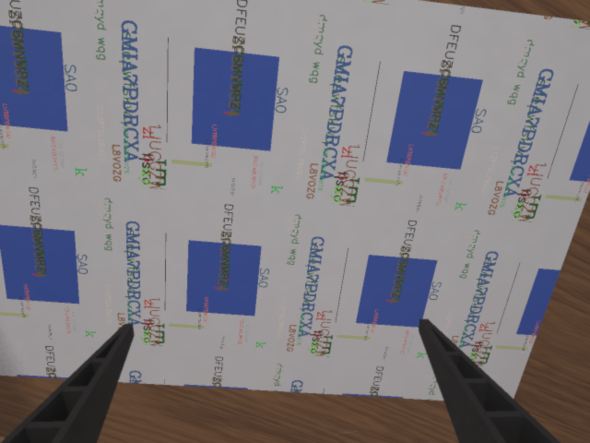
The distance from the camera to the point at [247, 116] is 22.6 centimetres.
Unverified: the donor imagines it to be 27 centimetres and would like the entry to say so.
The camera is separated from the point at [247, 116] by 22.6 centimetres.
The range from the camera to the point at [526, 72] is 22.3 centimetres.
